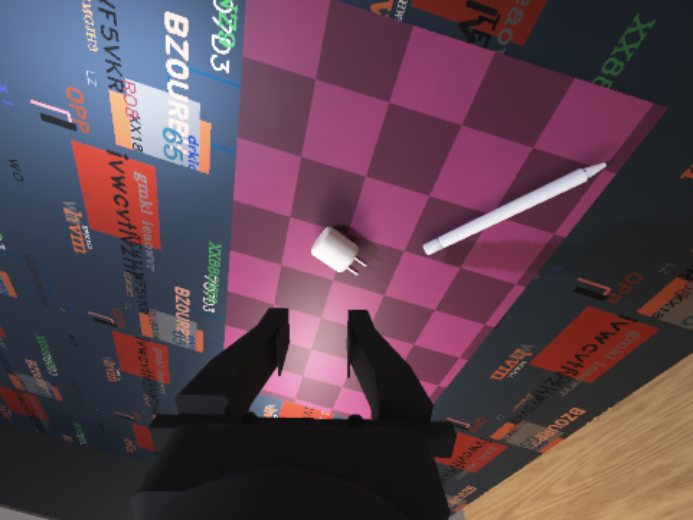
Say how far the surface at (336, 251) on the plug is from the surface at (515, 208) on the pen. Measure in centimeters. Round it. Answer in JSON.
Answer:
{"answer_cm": 15}
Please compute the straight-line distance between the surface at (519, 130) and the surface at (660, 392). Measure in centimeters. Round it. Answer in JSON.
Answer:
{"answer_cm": 49}
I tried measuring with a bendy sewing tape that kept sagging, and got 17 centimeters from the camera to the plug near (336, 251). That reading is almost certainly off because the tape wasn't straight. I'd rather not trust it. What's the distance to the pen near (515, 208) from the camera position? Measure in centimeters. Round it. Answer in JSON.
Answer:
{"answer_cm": 23}
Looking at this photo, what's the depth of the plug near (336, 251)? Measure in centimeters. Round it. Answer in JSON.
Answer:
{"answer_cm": 25}
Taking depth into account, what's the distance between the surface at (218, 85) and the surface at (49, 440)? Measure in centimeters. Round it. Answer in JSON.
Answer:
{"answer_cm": 81}
